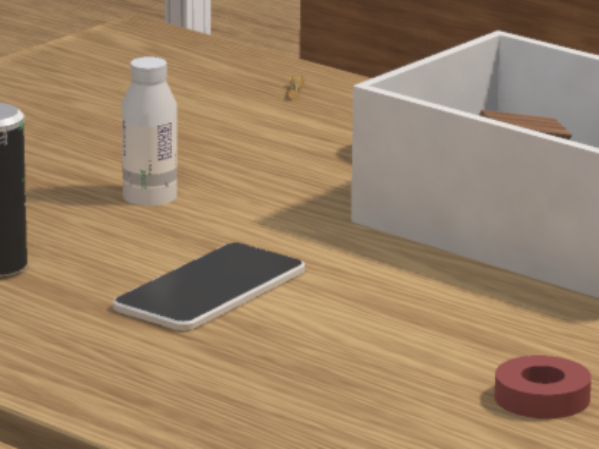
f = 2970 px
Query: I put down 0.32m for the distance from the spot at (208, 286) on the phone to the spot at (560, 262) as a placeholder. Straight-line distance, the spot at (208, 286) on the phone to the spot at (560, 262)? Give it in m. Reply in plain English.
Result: Estimated: 0.28m.
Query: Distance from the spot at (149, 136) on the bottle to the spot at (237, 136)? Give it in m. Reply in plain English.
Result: ~0.2m
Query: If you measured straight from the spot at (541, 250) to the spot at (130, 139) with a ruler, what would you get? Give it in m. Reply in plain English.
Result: roughly 0.38m
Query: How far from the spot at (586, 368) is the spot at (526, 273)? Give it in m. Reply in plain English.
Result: 0.23m or so.
